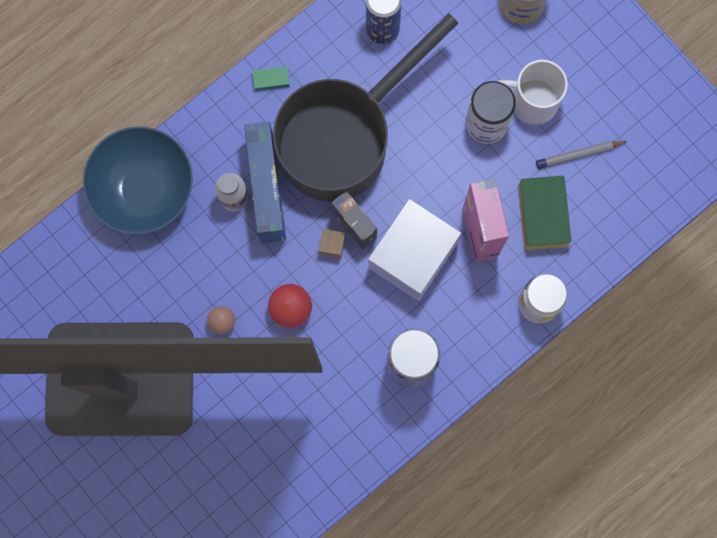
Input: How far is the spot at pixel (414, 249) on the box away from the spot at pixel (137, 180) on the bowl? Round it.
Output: About 45 centimetres.
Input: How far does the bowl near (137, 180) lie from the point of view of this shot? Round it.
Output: Around 214 centimetres.
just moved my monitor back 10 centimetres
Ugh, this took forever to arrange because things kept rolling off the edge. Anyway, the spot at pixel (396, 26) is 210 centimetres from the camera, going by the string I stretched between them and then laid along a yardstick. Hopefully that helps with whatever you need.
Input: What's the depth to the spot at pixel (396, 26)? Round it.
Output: The depth is 210 centimetres.
